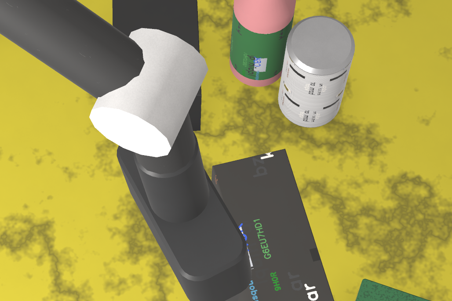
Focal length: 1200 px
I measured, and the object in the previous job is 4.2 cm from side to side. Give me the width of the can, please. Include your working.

Distance ≈ 117.8 cm
Edges: (283, 63), (346, 79)
Size in the image = √((346 − 283)² + (79 − 63)²) = 65 px
Real size = distance × size in the image ÷ focal length = 117.8 × 65 ÷ 1200 = 6.4 cm
